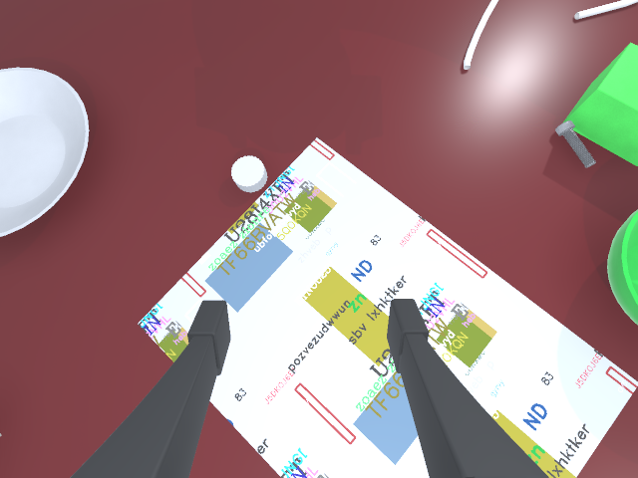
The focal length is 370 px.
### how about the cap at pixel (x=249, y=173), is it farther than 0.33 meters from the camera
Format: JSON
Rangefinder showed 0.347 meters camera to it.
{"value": true}

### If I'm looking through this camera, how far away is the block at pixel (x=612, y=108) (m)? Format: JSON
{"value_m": 0.309}

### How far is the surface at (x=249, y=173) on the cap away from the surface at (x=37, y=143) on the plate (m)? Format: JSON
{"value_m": 0.234}

